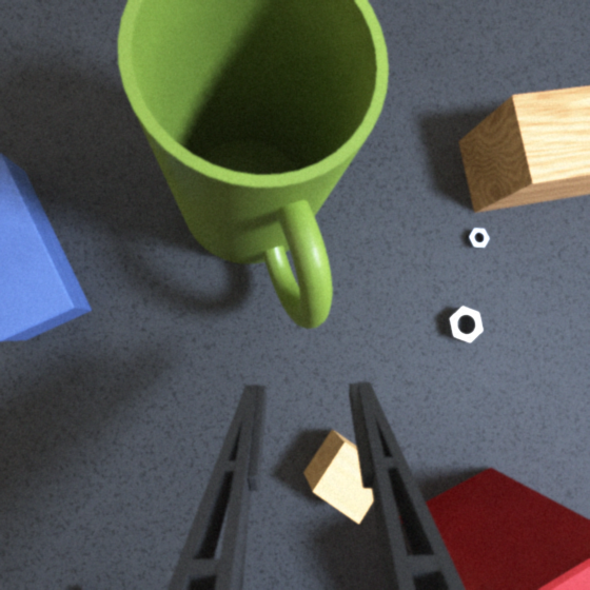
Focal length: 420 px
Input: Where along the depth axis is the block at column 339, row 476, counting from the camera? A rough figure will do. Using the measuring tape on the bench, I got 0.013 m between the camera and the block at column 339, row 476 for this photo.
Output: That 0.013 m doesn't fit this picture. I'd estimate 0.18 m.
